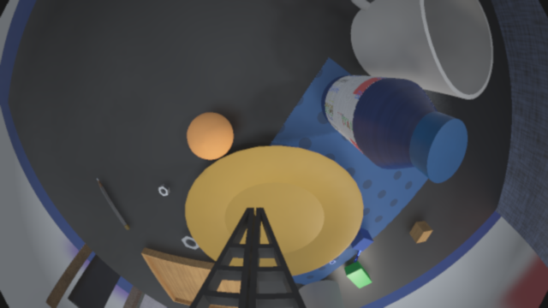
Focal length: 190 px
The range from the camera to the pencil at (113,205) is 22.3 centimeters.
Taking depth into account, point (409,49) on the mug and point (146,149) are 26.5 centimeters apart.
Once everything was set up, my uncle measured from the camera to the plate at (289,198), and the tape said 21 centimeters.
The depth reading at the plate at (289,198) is 21 centimeters.
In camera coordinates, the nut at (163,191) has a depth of 20.9 centimeters.
